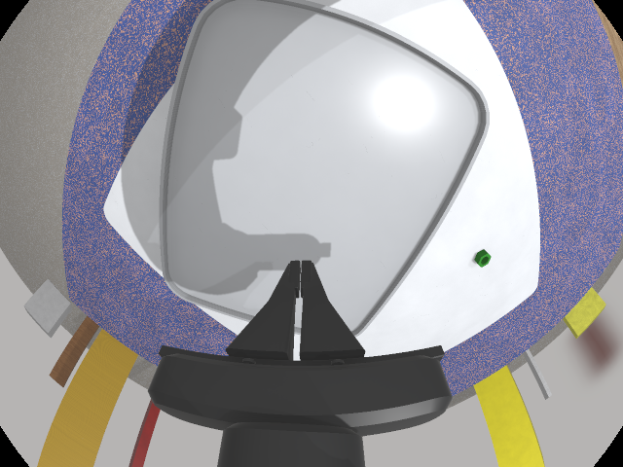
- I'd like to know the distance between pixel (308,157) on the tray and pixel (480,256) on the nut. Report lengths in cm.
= 19.3
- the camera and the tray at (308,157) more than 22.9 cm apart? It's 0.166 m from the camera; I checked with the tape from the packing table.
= No
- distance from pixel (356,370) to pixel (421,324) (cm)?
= 25
